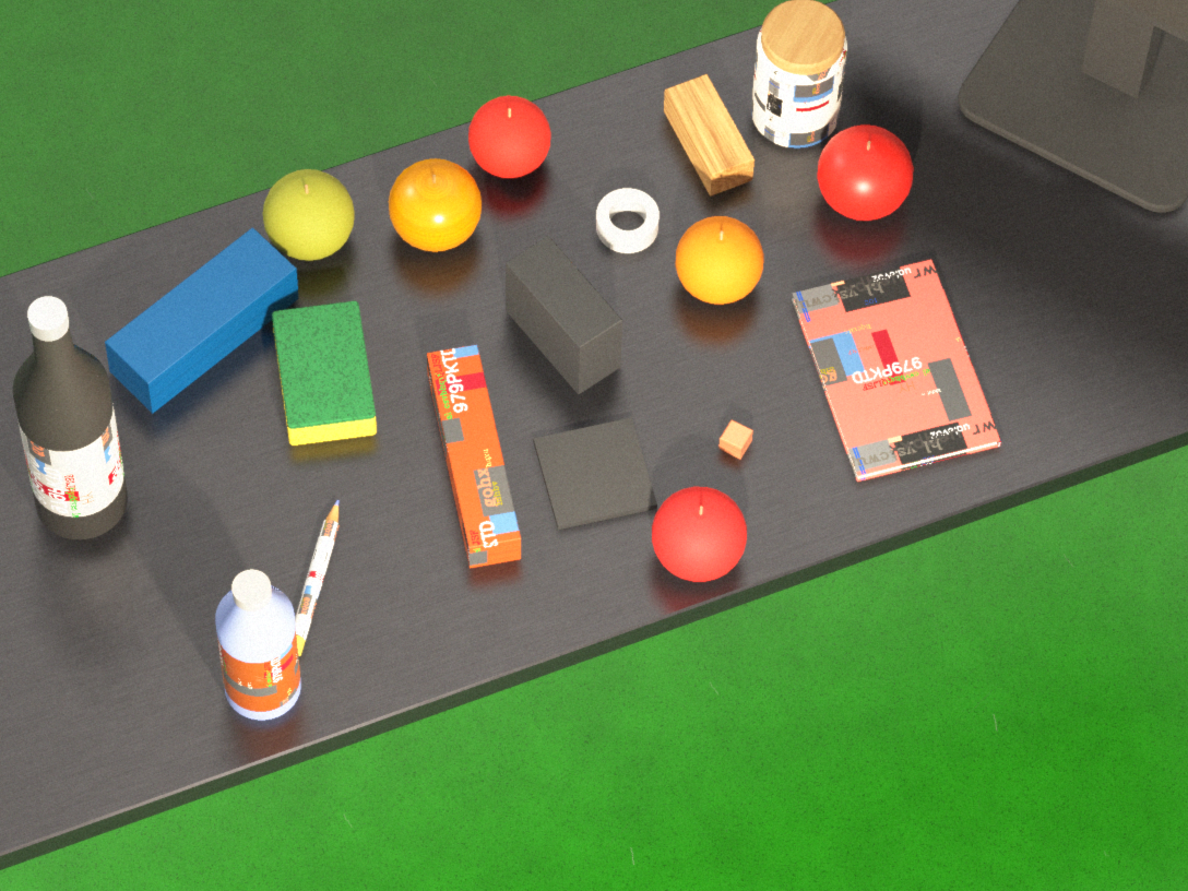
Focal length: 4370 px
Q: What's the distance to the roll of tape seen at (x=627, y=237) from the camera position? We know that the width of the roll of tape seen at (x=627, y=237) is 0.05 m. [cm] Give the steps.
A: Physical size = 5.0 cm (your figure)
Endpoints: (596, 220), (657, 220)
Size in pixels = 657 − 596 = 61 px
Depth = focal length × physical size ÷ size in pixels = 4370 × 5.0 ÷ 61 = 358.2 cm
